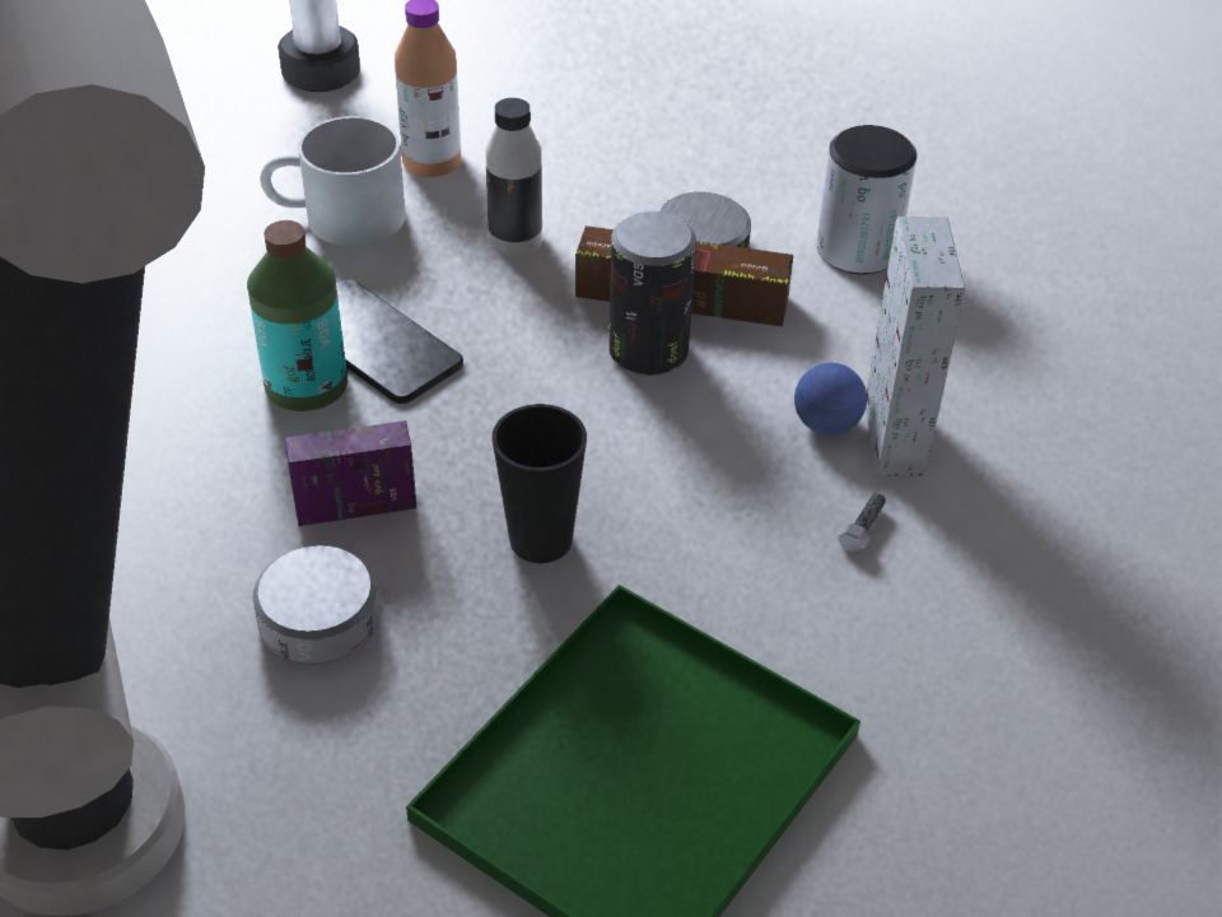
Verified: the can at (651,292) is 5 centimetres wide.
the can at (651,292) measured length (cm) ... 10
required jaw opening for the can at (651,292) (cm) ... 5
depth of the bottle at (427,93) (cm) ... 118
